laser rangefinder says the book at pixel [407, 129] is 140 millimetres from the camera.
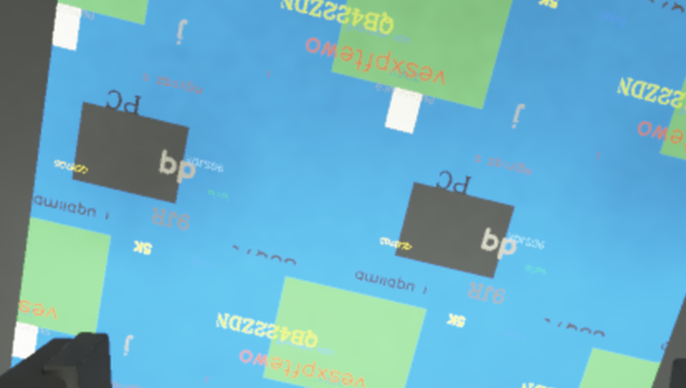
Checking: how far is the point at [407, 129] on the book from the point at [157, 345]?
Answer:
66 millimetres
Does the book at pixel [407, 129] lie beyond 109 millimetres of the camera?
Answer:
yes
